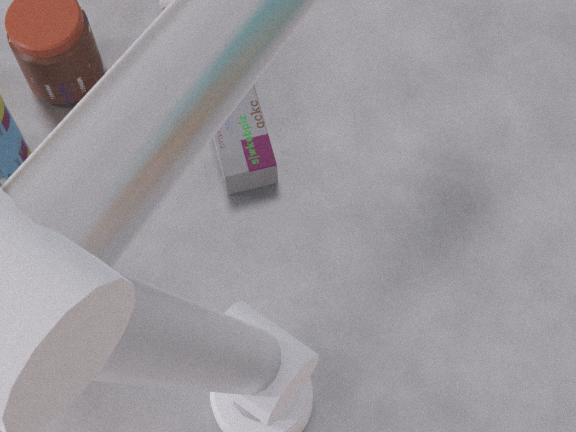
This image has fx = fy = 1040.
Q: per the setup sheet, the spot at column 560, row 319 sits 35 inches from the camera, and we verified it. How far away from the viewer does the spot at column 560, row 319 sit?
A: 35 inches
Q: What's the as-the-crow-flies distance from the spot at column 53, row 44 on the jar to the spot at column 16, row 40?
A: 1.3 inches
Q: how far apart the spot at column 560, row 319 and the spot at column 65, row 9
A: 19.9 inches
